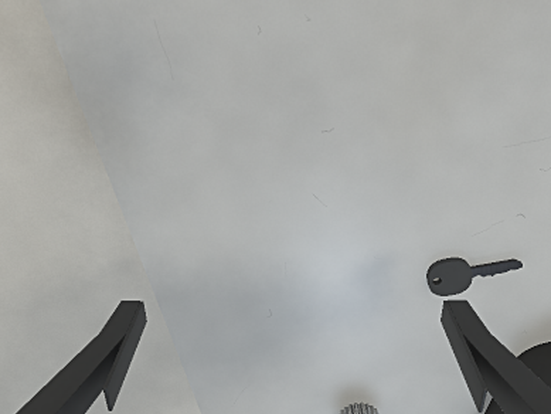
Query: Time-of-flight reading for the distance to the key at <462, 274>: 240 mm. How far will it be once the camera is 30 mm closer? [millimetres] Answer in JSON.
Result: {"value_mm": 210}
